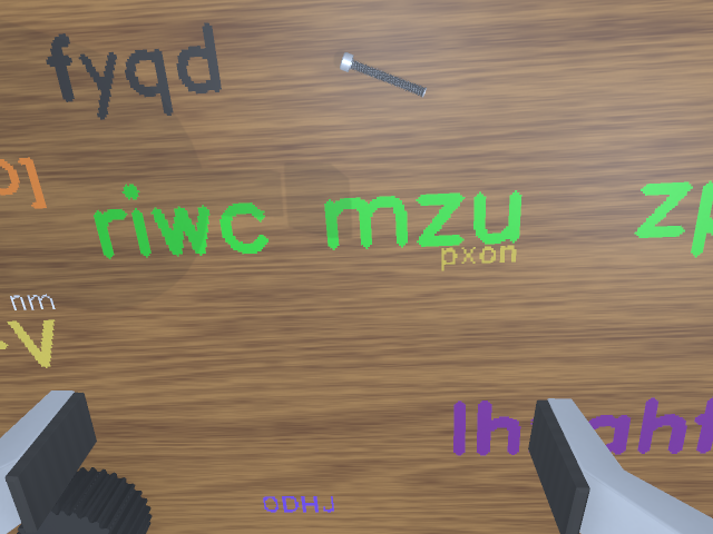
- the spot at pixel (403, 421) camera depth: 19 cm.
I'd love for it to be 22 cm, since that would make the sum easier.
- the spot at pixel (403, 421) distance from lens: 19 cm.
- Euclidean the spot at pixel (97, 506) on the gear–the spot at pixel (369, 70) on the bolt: 18 cm.
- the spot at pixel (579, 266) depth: 16 cm.
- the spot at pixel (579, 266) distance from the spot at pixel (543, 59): 6 cm.
